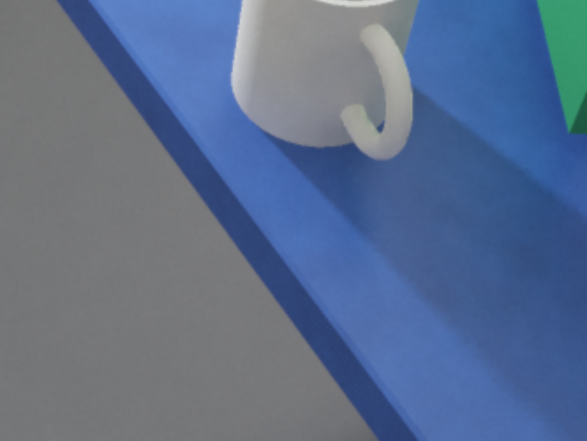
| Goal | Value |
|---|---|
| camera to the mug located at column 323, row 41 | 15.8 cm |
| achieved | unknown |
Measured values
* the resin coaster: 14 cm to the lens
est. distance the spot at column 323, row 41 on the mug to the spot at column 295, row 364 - 84.6 cm.
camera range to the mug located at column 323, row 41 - 55.2 cm.
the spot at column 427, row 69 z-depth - 63.6 cm.
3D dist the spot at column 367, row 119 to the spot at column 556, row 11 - 11 cm.
